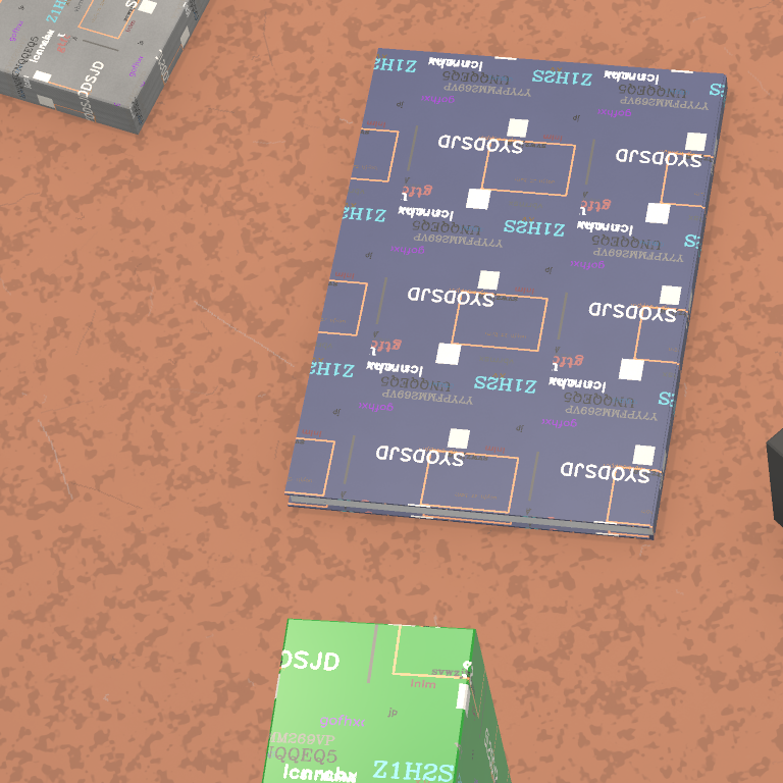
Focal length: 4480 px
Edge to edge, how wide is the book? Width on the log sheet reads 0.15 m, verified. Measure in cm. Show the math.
True size = 15.0 cm (as stated)
So the width is 15.0 cm.
